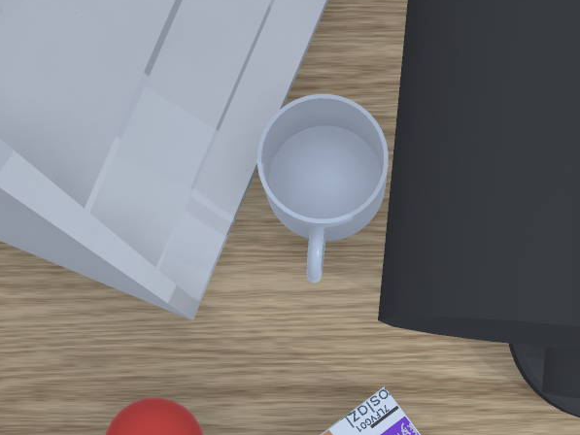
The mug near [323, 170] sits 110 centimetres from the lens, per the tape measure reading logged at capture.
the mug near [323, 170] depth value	110 centimetres.
